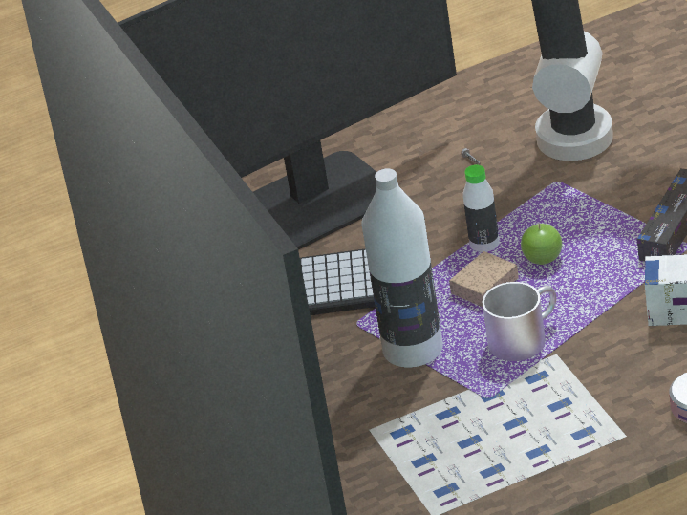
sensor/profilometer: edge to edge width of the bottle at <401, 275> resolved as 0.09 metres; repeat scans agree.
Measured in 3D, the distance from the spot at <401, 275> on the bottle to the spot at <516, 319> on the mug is 0.19 metres.
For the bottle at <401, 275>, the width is 0.09 metres.
